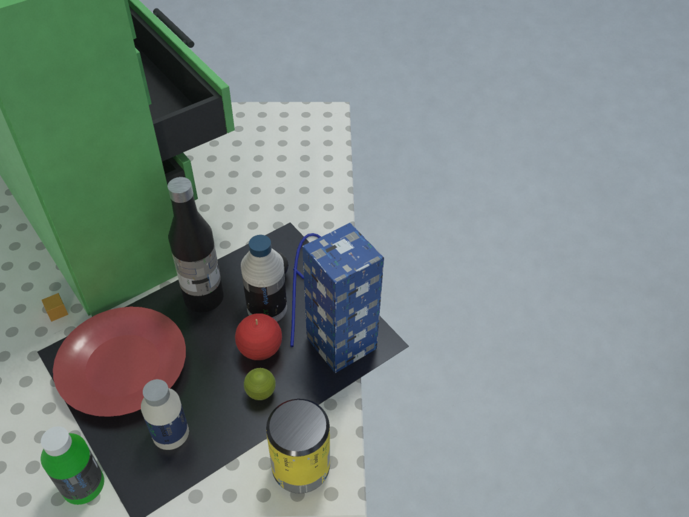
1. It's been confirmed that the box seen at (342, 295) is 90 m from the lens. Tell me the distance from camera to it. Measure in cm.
About 89.5 cm, going by the photo. Is 90 m a typo?
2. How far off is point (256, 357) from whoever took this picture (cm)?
100.2 cm
